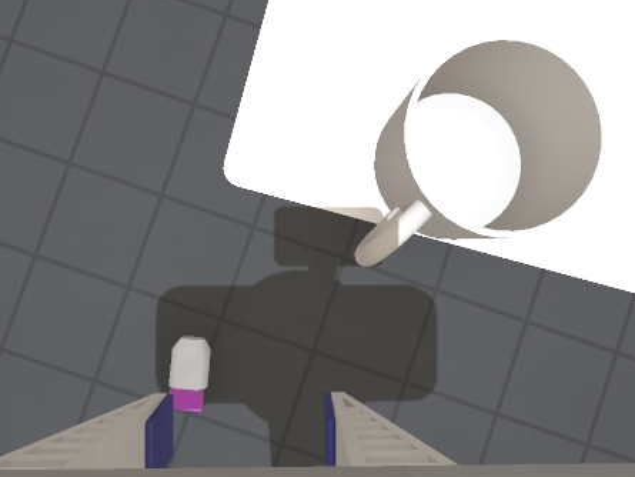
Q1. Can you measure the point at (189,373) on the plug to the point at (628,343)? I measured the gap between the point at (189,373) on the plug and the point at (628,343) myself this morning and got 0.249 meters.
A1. 0.249 meters

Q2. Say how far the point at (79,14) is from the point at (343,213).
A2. 0.189 meters

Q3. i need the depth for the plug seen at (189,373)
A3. 0.289 meters

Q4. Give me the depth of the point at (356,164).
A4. 0.308 meters

